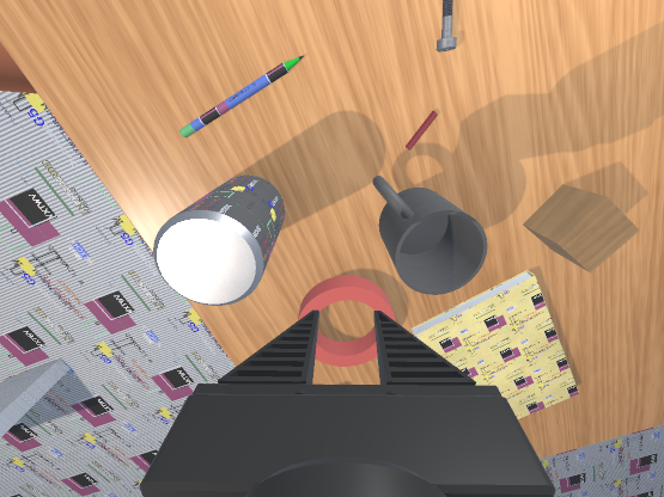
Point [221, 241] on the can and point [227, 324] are 0.203 m apart.
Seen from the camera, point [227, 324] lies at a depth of 0.353 m.
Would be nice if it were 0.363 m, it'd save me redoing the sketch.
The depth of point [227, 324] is 0.353 m.
